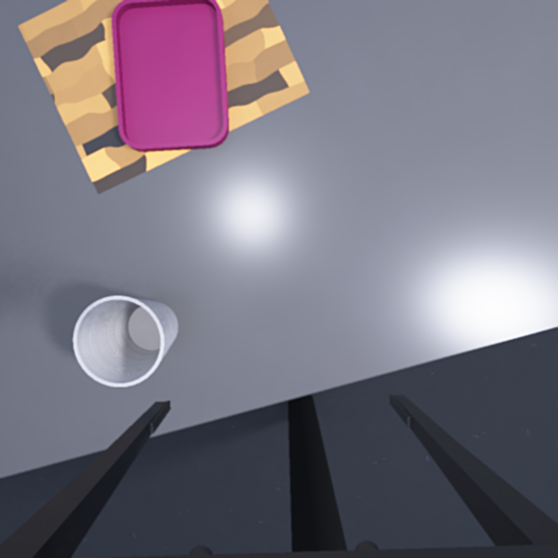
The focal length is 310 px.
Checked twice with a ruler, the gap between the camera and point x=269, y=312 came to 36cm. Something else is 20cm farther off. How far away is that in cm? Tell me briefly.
Going by the figure you gave, it's 56cm.
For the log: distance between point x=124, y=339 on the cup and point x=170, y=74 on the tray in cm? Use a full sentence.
A string stretched from point x=124, y=339 on the cup to point x=170, y=74 on the tray would measure 30cm.
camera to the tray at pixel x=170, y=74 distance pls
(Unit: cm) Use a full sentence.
Along the camera's viewing axis, the tray at pixel x=170, y=74 is 34.9cm out.
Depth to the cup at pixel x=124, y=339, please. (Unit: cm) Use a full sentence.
The distance from the camera to the cup at pixel x=124, y=339 is 34.8cm.
